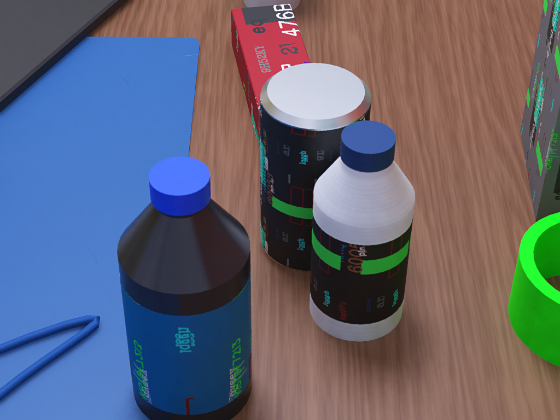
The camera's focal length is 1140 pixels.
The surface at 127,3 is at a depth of 98.2 centimeters.
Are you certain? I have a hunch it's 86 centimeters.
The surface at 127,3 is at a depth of 98.2 centimeters.
